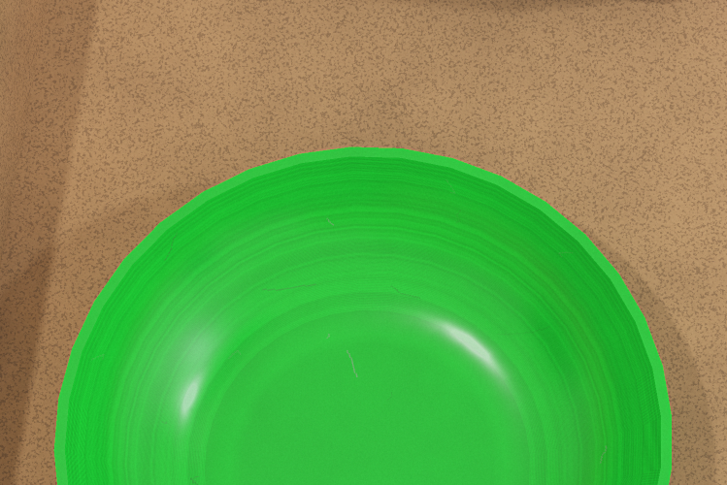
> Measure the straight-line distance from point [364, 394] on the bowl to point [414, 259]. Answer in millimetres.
Roughly 42 mm.
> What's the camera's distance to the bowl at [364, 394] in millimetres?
Depth: 829 mm.
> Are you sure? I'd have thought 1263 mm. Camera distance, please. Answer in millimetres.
Estimated at 829 mm.
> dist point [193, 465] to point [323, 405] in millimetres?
Roughly 42 mm in a straight line.
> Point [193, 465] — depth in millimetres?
It's 822 mm away.
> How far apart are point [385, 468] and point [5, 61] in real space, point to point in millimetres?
My estimate is 162 mm.
